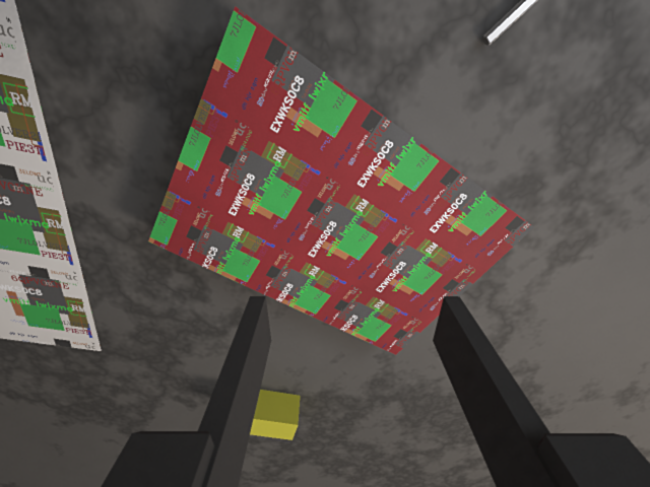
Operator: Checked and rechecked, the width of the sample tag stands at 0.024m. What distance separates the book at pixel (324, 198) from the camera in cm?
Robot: 17.7
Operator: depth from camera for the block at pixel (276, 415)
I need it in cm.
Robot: 28.6
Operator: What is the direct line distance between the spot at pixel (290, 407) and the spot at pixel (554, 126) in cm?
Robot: 33.5
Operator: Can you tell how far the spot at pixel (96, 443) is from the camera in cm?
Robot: 35.5
